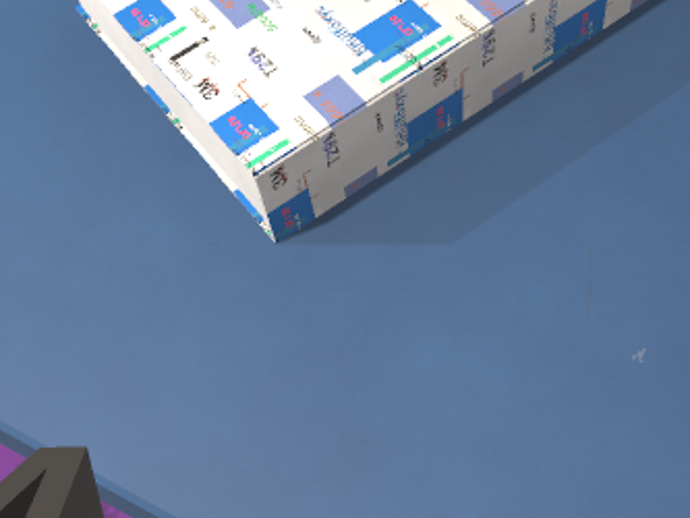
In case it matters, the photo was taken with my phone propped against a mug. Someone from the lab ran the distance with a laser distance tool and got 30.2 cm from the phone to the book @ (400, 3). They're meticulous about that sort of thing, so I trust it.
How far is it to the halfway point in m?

0.151 m

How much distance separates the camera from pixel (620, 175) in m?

0.299 m

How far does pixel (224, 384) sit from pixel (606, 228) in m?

0.117 m

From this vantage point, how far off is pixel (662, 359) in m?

0.265 m

